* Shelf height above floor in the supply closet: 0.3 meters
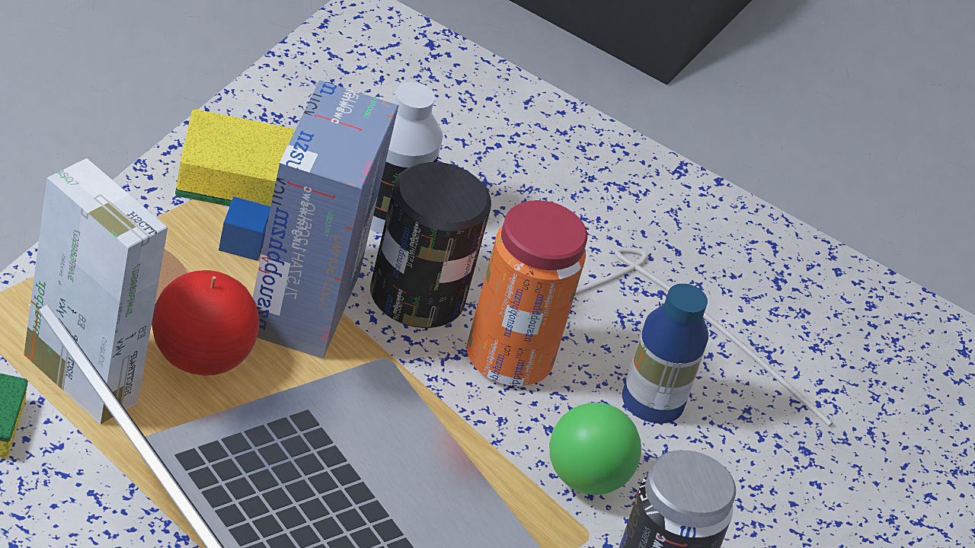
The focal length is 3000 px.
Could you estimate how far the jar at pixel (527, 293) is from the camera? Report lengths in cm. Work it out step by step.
Physical size ≈ 14.5 cm
Opposite edges: (503, 383), (553, 202)
Apparent size = √((553 - 503)² + (383 - 202)²) = 188 px
Distance from the camera = focal length · physical size / apparent size = 3000 · 14.5 / 188 = 231.4 cm
